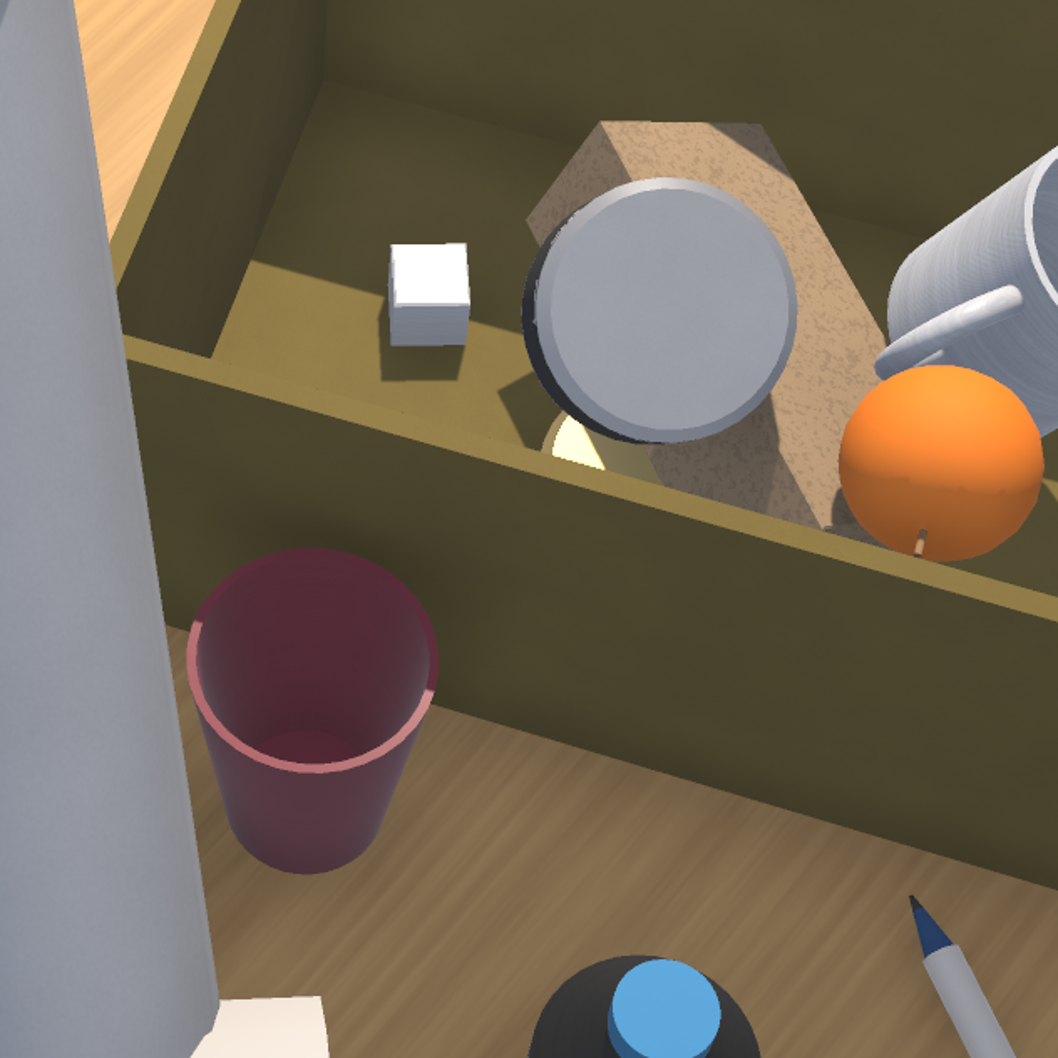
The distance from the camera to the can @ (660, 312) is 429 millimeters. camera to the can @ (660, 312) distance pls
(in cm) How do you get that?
Depth: about 42.9 cm (from the question)
Answer: 42.9 cm
